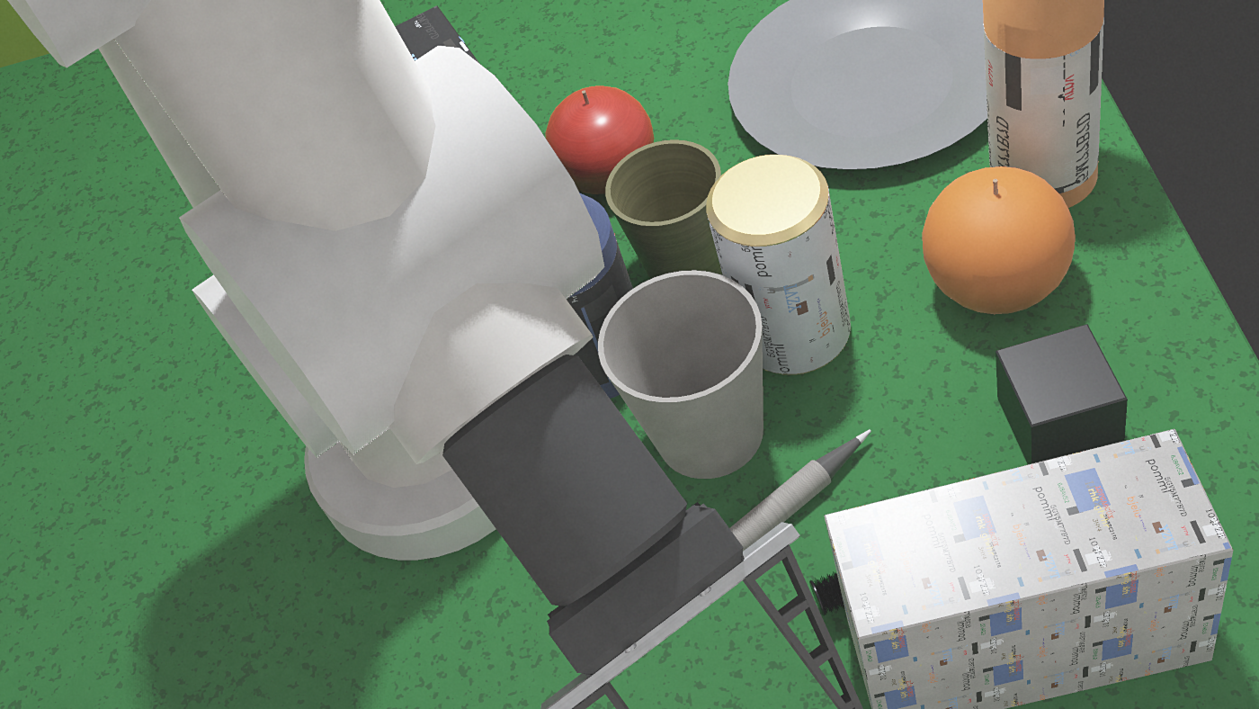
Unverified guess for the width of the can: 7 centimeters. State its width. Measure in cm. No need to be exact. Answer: 6 centimeters
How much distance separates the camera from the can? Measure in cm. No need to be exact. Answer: 77 centimeters
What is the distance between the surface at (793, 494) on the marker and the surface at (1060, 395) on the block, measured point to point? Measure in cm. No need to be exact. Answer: 15 centimeters
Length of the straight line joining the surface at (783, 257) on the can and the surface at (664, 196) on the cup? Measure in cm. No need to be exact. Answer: 16 centimeters
